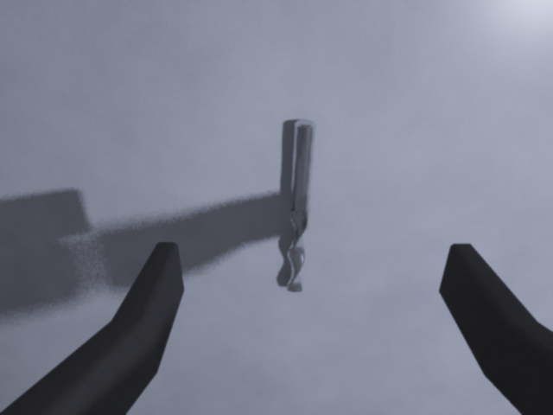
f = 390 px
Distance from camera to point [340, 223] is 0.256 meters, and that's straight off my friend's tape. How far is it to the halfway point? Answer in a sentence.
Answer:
It works out to 0.128 meters.
